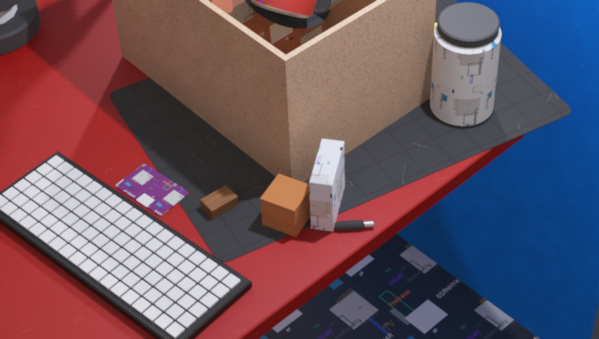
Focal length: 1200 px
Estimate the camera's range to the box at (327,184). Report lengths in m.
I'd say 1.46 meters.
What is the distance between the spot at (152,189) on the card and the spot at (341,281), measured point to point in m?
Around 1.03 meters, point to point.
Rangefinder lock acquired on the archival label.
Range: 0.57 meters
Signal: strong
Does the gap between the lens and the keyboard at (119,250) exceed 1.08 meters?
Yes
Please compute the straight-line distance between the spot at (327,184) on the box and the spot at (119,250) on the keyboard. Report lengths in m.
My estimate is 0.27 meters.
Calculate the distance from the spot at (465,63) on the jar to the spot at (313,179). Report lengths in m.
Somewhere around 0.26 meters.
